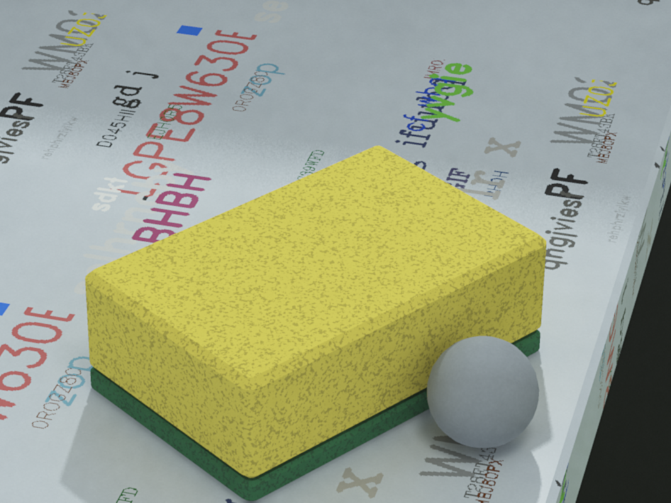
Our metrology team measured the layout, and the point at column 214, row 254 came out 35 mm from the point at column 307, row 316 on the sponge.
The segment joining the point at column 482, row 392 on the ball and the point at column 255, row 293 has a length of 58 mm.
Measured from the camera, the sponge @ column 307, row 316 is 556 mm away.
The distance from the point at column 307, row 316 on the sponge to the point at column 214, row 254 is 35 mm.
